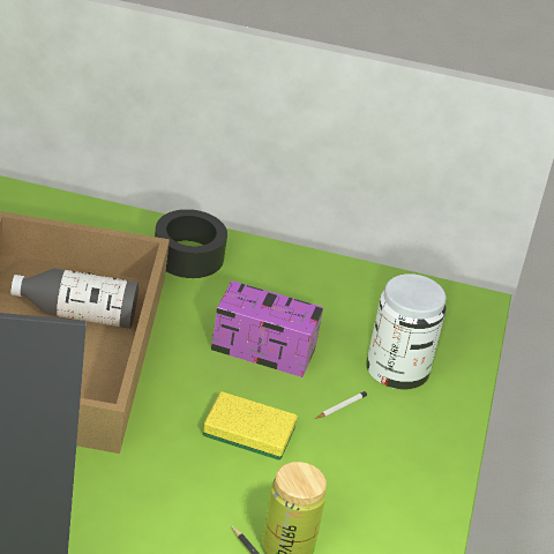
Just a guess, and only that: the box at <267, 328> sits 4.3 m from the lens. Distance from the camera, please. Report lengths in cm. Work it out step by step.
True size ≈ 10.2 cm
Edge pixels: (255, 363), (276, 293)
Apparent size = √((276 − 255)² + (363 − 293)²) = 73 px
Focal length ≈ 1680 px
Distance from the camera = focal length × true size / apparent size = 1680 × 10.2 / 73 = 234.7 cm
